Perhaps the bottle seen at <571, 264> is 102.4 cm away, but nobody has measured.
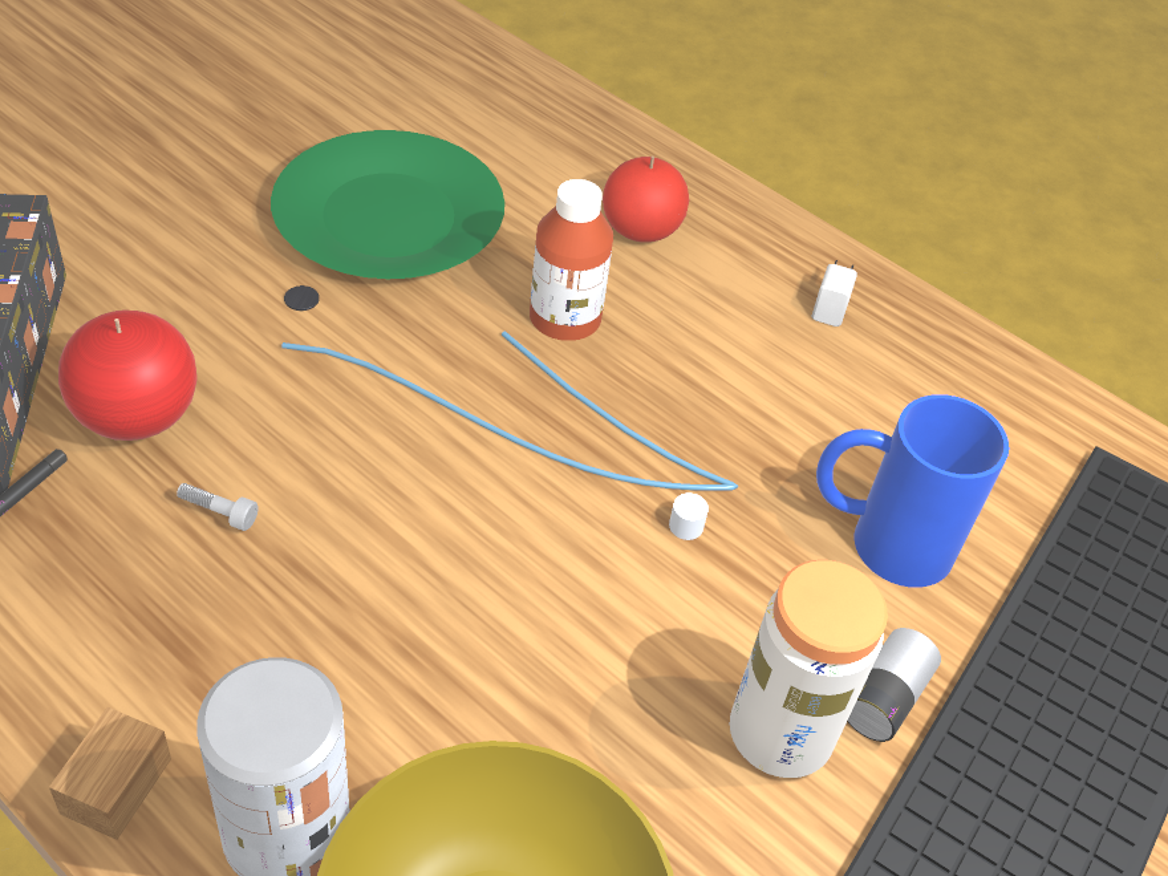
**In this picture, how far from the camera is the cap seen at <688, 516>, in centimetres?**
85.9 cm

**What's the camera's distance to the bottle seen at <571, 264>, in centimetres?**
93 cm

